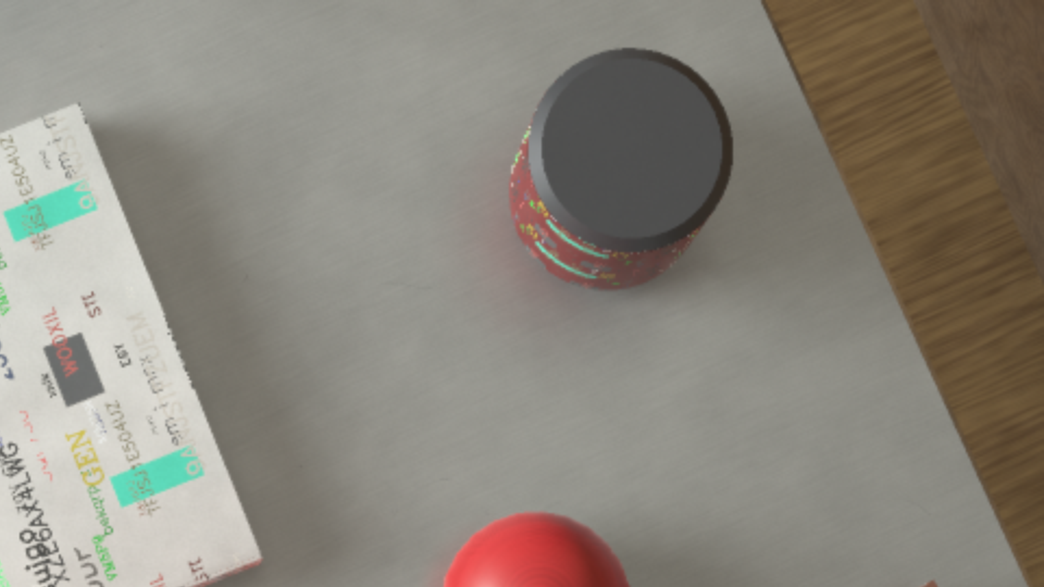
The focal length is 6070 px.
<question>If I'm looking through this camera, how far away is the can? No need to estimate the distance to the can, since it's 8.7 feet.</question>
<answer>8.7 feet</answer>
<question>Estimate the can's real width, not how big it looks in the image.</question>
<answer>About 0.3 feet</answer>
